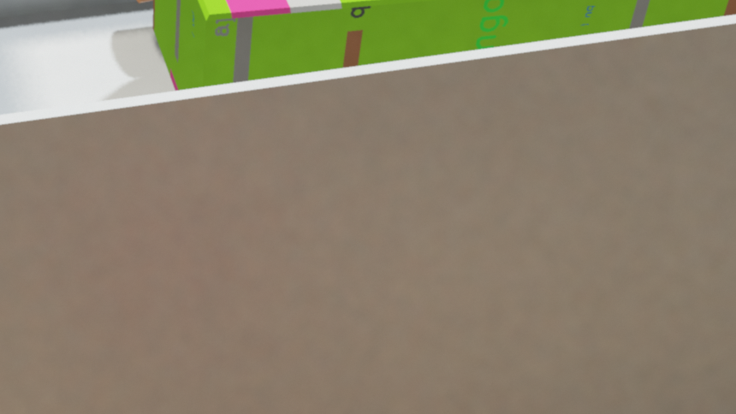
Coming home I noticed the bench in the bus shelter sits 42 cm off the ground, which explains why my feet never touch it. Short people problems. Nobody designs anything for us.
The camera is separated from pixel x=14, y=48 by 61.5 cm.
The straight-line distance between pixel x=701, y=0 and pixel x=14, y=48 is 35.6 cm.
